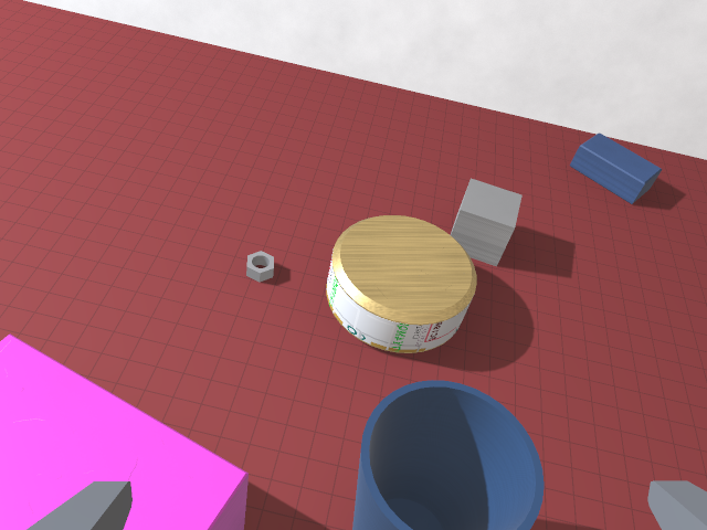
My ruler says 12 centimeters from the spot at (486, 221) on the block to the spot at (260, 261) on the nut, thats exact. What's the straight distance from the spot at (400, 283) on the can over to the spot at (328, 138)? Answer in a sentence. The segment joining the spot at (400, 283) on the can and the spot at (328, 138) has a length of 15.4 centimeters.
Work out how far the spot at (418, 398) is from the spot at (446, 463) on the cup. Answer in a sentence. A straight line from the spot at (446, 463) on the cup to the spot at (418, 398) would be 3.7 centimeters long.
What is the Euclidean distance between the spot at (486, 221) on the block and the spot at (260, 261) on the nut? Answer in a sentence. The vector from the spot at (486, 221) on the block to the spot at (260, 261) on the nut has a length of 12 centimeters.
